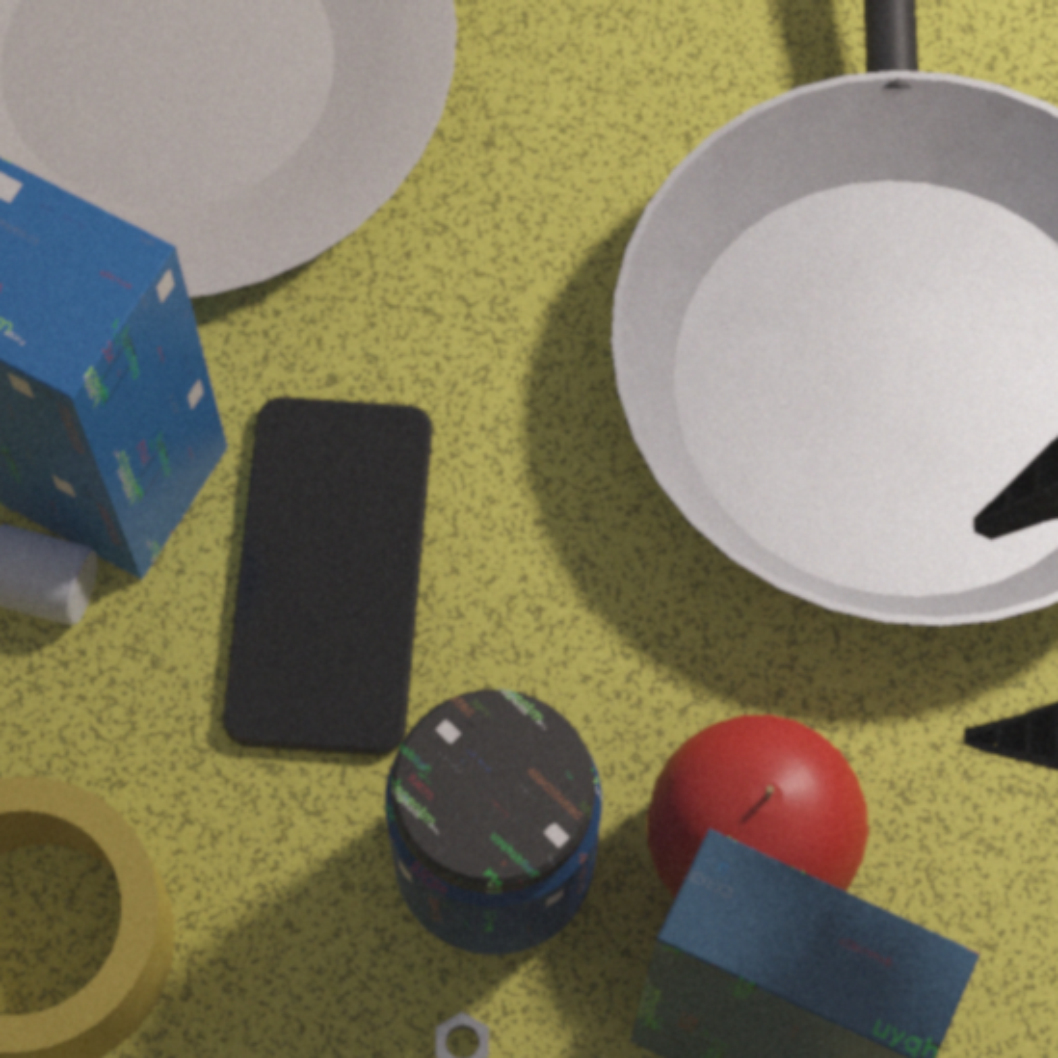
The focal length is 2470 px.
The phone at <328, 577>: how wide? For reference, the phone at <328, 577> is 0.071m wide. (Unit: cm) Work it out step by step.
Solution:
Real size ≈ 7.1 cm (from the question)
There's nothing to calculate: the width is 7.1 cm.
